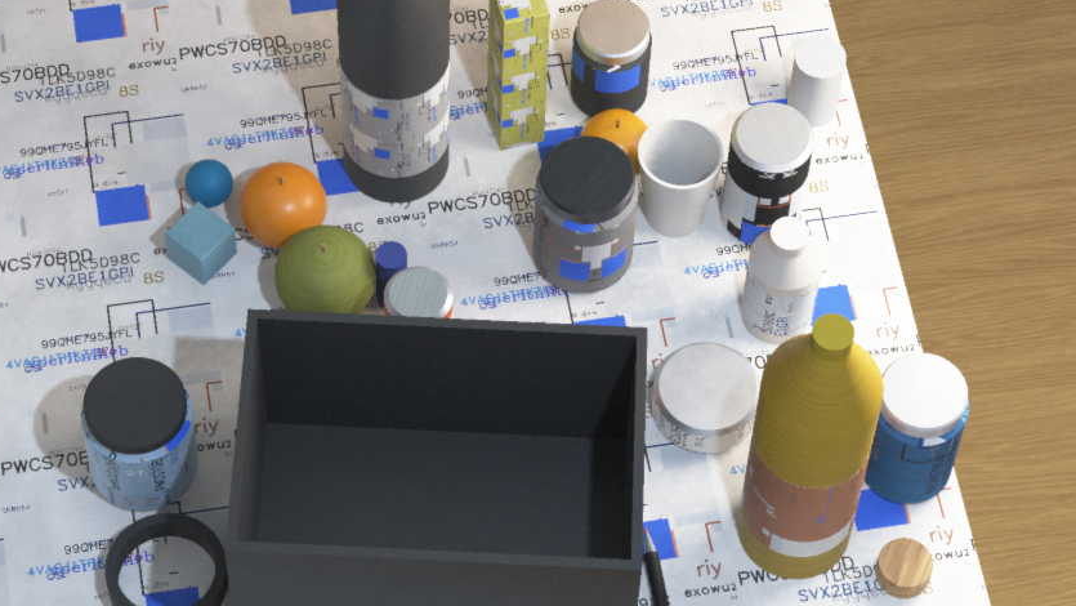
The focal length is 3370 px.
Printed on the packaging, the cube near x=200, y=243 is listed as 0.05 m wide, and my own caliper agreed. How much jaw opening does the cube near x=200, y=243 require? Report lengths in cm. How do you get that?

True size = 5.0 cm (given)
So the width is 5.0 cm.
